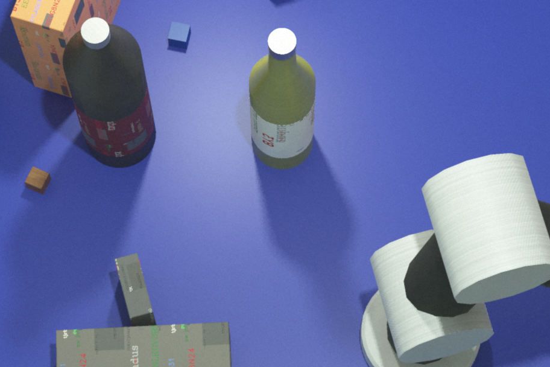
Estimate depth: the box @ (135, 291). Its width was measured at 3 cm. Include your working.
True size ≈ 3.0 cm (given)
Endpoints: (123, 295), (147, 288)
Apparent size = √((147 - 123)² + (295 - 288)²) = 25 px
Focal length ≈ 1790 px
Distance = focal length · true size / apparent size = 1790 · 3.0 / 25 = 214.8 cm
